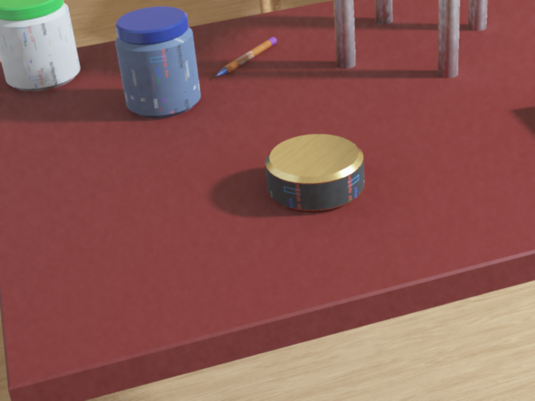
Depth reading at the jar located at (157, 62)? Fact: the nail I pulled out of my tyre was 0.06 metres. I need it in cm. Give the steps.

Actual size: about 11.7 cm
Edge pixels: (149, 7), (164, 117)
Apparent size = sqrt((164 - 149)^2 + (117 - 7)^2) = 111 px
Focal length: about 920 px
Depth = focal length * actual size / apparent size = 920 * 11.7 / 111 = 97.0 cm
